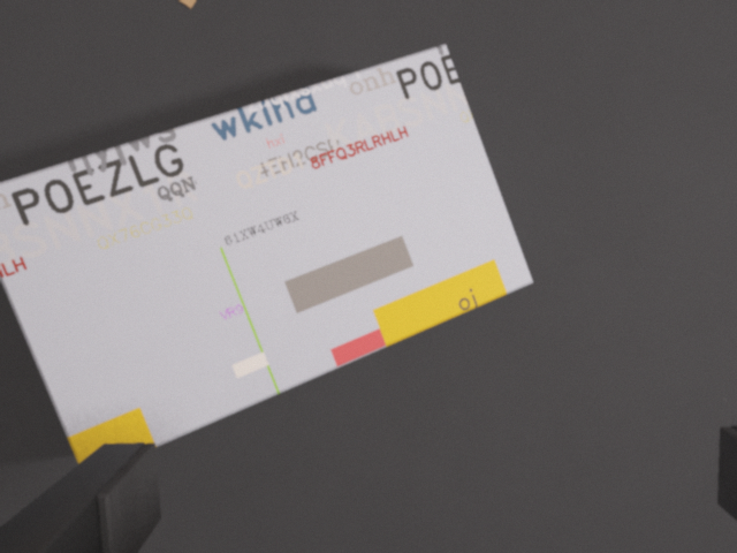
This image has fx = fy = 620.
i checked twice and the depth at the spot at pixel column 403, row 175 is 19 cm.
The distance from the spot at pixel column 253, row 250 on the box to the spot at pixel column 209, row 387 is 4 cm.
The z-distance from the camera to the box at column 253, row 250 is 18 cm.
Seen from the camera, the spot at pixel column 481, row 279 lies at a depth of 20 cm.
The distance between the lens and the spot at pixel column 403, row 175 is 19 cm.
